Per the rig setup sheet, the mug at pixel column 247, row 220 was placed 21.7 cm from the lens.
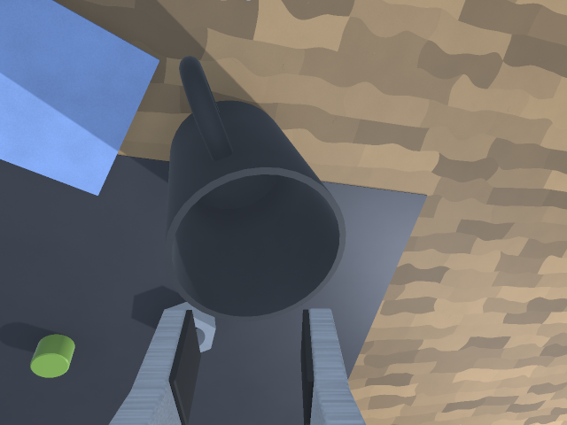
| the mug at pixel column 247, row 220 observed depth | 21.7 cm |
